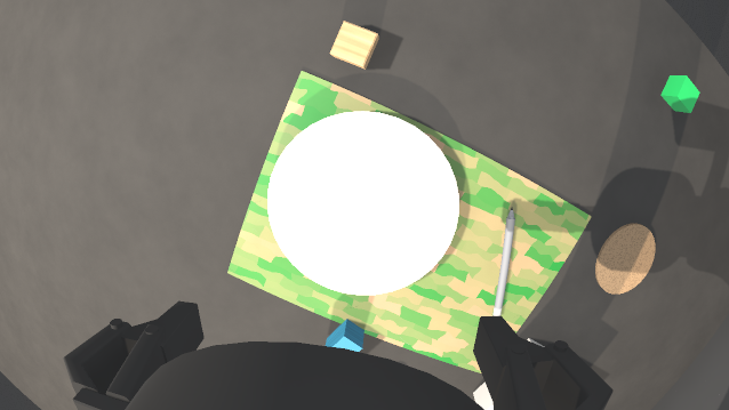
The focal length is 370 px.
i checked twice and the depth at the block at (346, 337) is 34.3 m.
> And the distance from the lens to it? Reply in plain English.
I think there's been a mix-up: it looks like 34.3 centimetres, not 34.3 m.
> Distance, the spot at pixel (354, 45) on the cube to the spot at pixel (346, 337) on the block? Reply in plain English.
26.7 centimetres or so.
